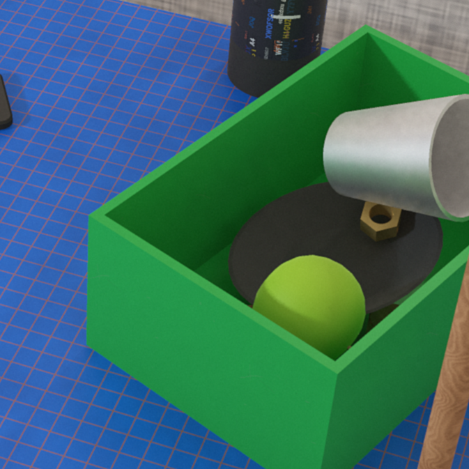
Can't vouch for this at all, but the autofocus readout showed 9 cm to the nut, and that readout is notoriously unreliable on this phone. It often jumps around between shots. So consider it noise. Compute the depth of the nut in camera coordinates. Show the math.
Actual size ≈ 2.6 cm
Endpoints: (361, 218), (398, 227)
Size in the image = sqrt((398 - 361)^2 + (227 - 218)^2) = 38 px
Focal length ≈ 1600 px
Distance from the camera = focal length * actual size / size in the image = 1600 * 2.6 / 38 = 109.5 cm
